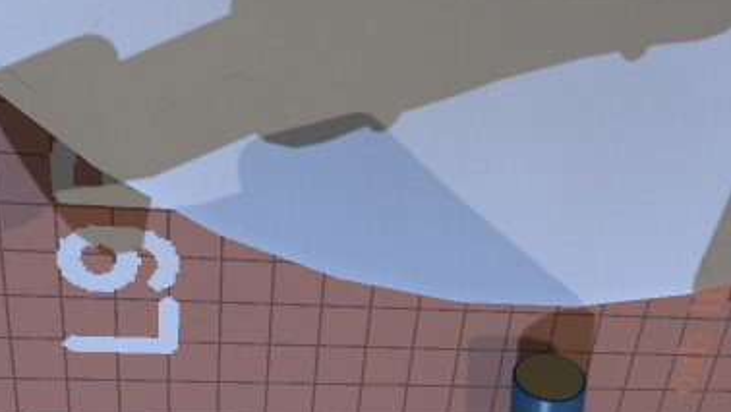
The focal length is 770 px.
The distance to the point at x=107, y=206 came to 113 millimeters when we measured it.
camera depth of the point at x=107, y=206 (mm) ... 113
